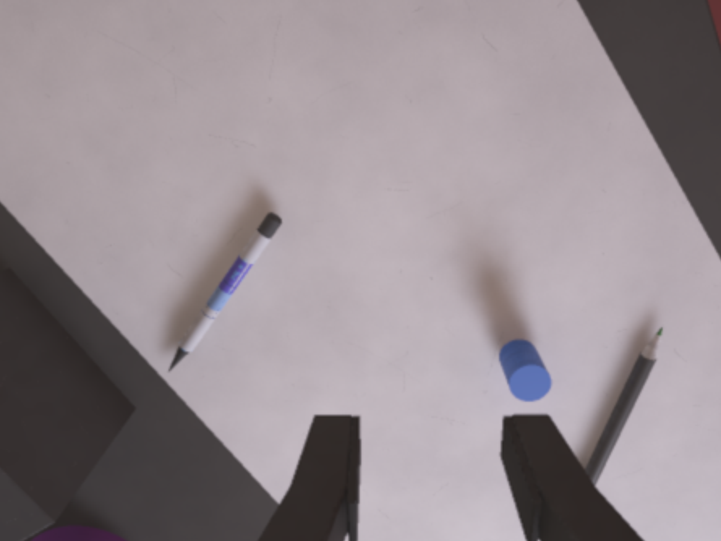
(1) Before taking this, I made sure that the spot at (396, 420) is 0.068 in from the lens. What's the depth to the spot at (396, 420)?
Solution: Roughly 12.3 in. The 0.068 in figure must have the wrong number or unit.
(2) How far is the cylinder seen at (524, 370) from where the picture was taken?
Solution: 10.6 in from the camera.
